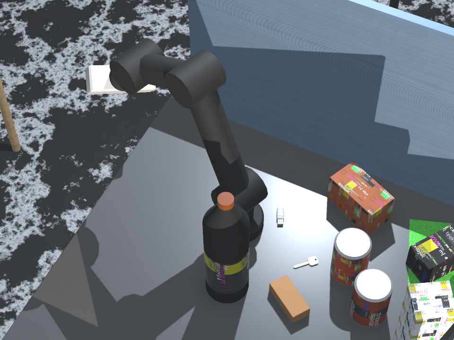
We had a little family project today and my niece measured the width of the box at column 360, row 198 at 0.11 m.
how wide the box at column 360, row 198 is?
It's 0.11 m, as stated.

